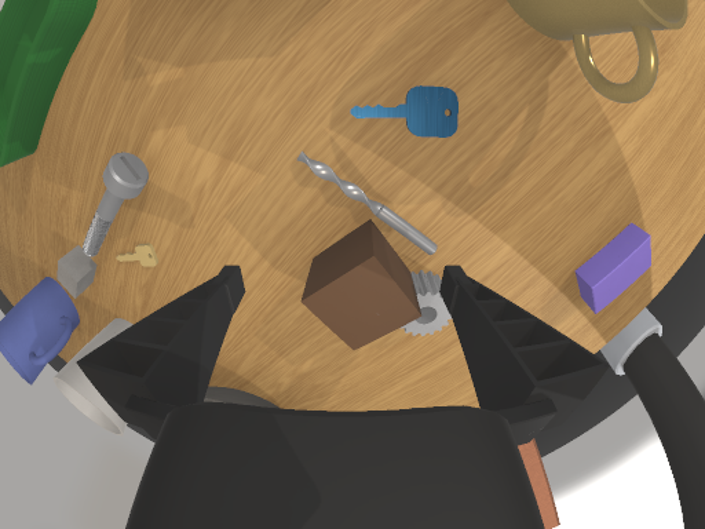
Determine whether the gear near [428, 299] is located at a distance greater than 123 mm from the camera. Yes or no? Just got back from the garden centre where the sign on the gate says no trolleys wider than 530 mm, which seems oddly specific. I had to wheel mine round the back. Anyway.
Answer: yes
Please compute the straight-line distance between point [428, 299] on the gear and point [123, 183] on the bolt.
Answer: 193 mm
